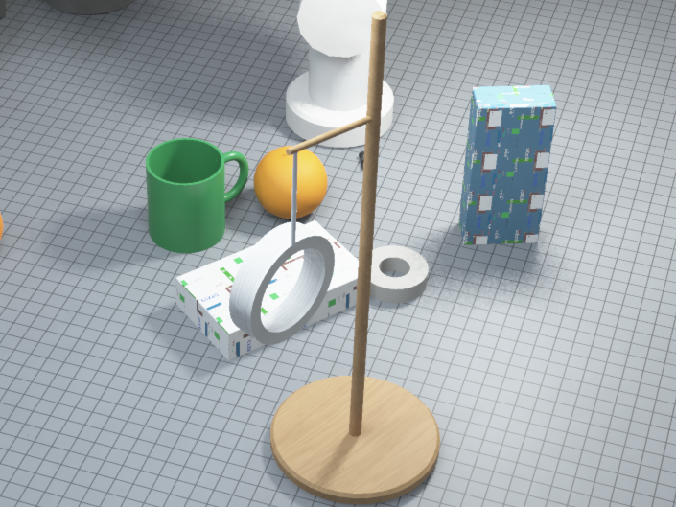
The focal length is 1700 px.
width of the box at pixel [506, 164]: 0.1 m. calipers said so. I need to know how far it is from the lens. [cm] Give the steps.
Actual size: about 10.0 cm (as stated)
Edge pixels: (465, 161), (547, 169)
Size in pixels = sqrt((547 - 465)^2 + (169 - 161)^2) = 82 px
Depth = focal length * actual size / size in pixels = 1700 * 10.0 / 82 = 207.3 cm
